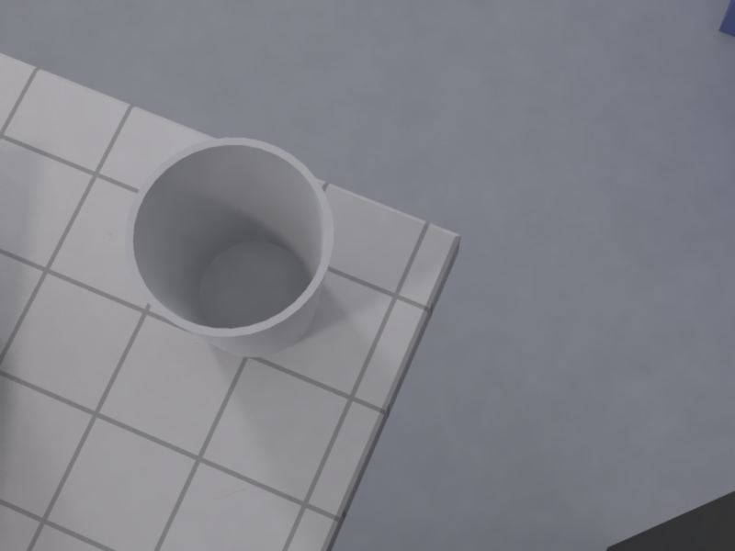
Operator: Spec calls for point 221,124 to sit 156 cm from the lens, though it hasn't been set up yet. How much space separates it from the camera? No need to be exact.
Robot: 152 cm.
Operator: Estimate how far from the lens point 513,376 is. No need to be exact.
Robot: 143 cm.
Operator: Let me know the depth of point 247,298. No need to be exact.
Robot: 55 cm.
